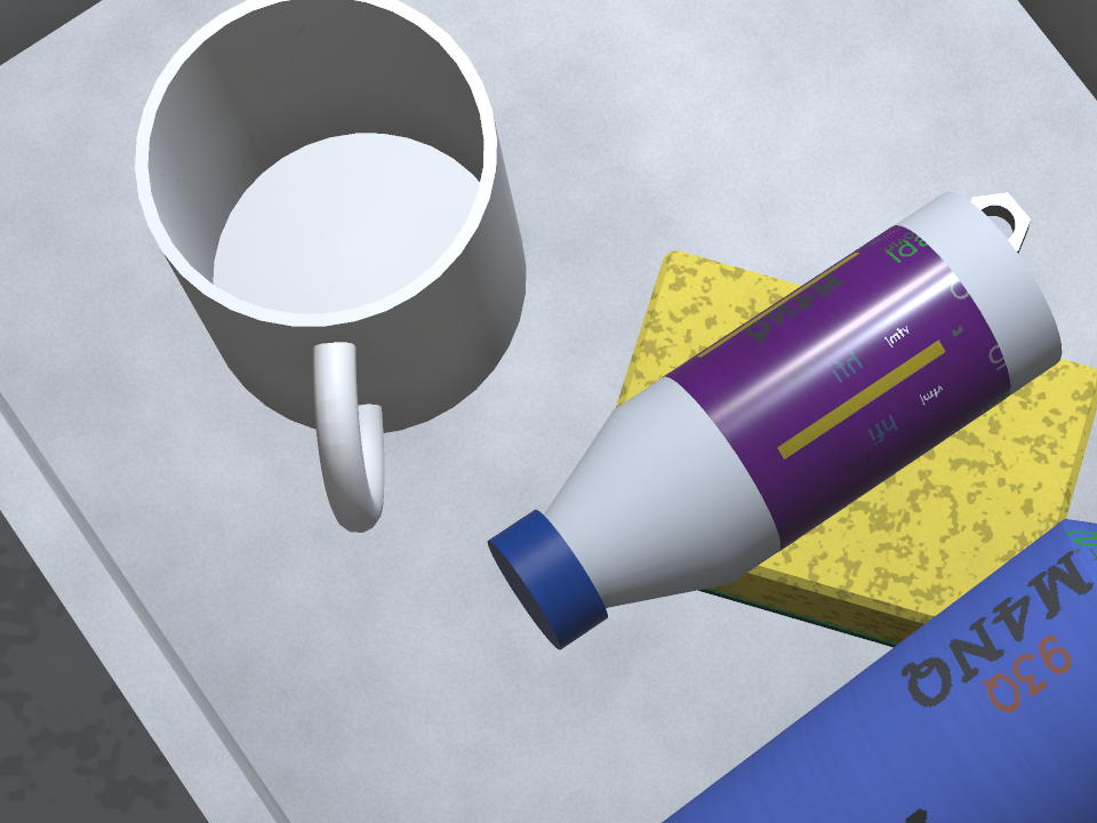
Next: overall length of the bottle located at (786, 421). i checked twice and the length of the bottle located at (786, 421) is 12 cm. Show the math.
Actual span = 12.0 cm (your figure)
So the length is 12.0 cm.
